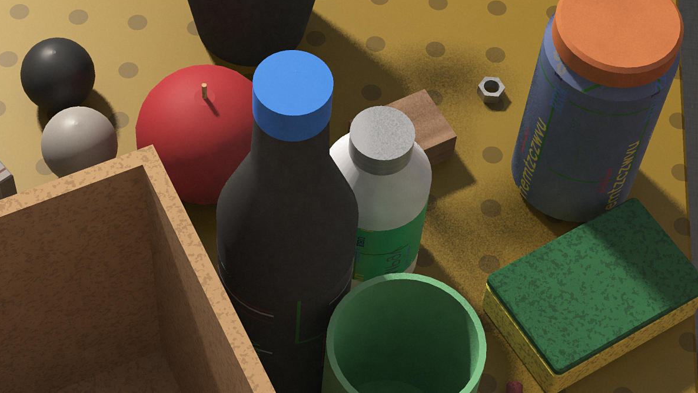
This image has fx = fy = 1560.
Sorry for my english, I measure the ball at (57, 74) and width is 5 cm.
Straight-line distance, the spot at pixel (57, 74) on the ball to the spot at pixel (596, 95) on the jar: 36 cm.
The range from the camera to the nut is 110 cm.
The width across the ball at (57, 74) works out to 5 cm.
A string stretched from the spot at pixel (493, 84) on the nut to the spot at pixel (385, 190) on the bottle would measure 21 cm.
